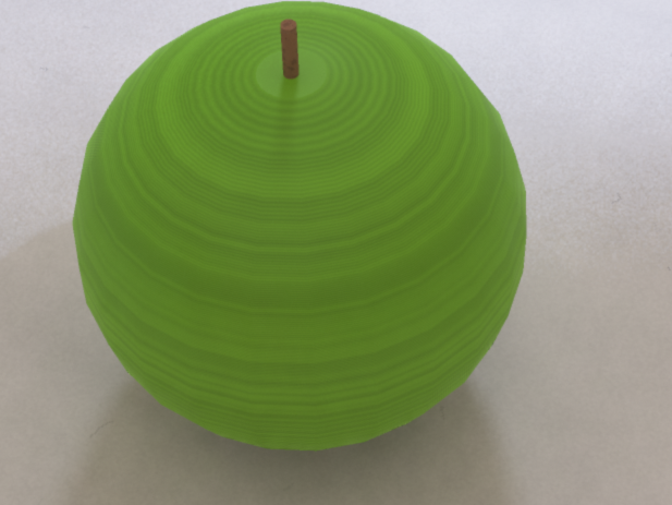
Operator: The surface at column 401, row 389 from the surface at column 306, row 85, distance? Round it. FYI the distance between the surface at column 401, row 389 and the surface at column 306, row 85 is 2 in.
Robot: 2 in, as you mentioned.
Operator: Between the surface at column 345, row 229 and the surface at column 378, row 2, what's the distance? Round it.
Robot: Straight line: 5 in.
